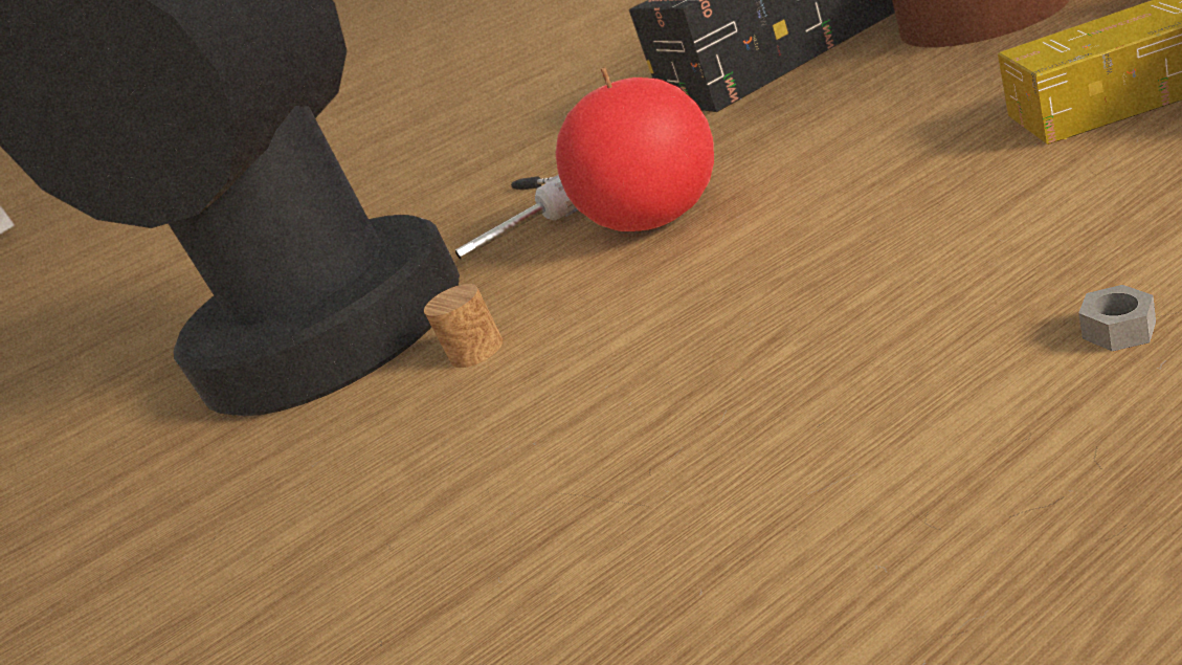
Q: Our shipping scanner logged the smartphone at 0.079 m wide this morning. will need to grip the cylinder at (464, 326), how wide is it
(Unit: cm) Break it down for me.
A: Distance ≈ 40.8 cm
Endpoints: (437, 338), (489, 313)
Size in the image = √((489 - 437)² + (338 - 313)²) = 58 px
Focal length ≈ 920 px
Physical size = distance · size in the image / focal length = 40.8 · 58 / 920 = 2.6 cm
